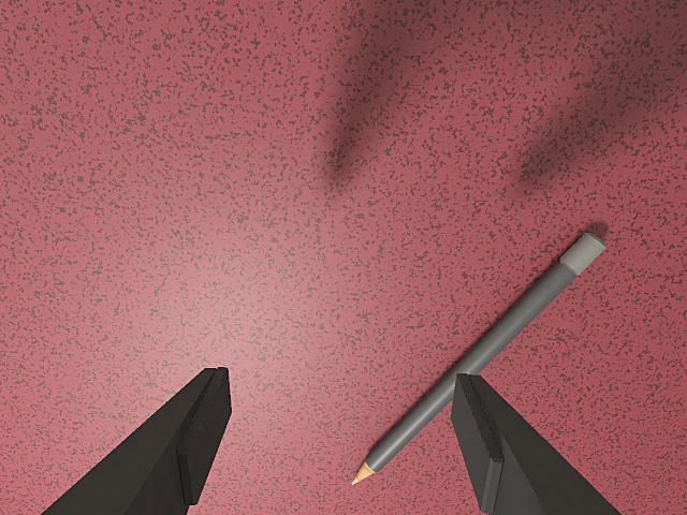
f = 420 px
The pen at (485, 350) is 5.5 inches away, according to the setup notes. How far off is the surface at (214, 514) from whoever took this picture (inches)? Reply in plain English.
The surface at (214, 514) has a depth from the camera of 6.9 inches.

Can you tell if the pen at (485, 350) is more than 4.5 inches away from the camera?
yes

